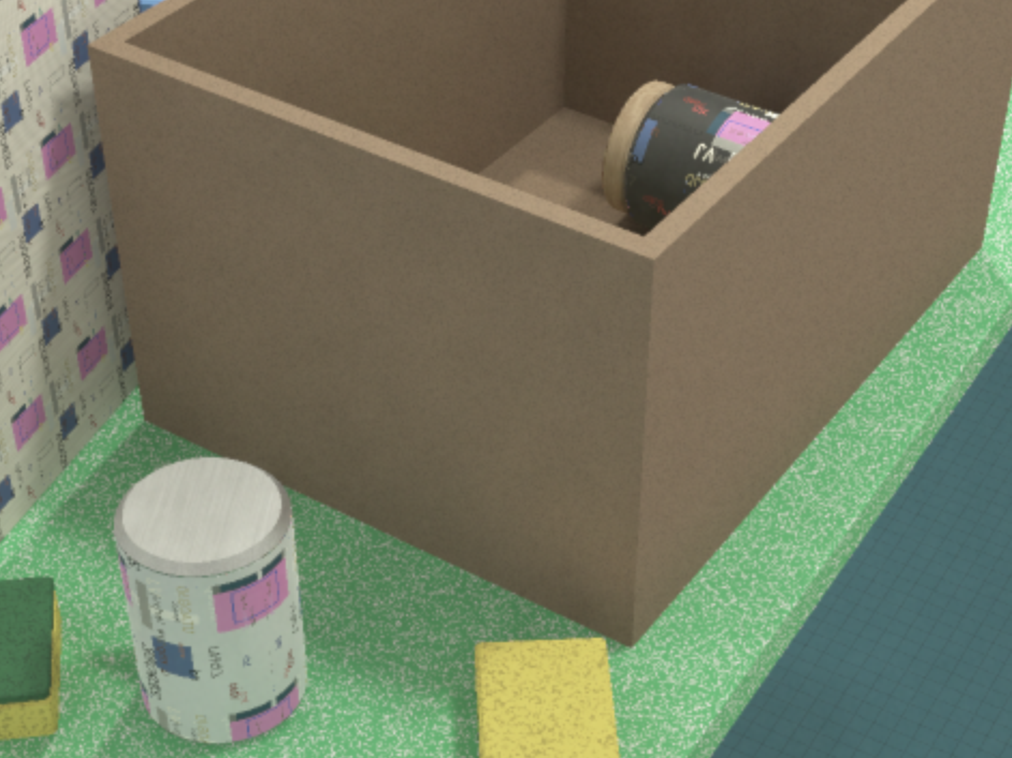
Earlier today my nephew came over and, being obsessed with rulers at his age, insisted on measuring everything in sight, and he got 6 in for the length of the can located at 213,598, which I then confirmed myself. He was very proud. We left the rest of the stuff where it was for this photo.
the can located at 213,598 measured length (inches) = 6
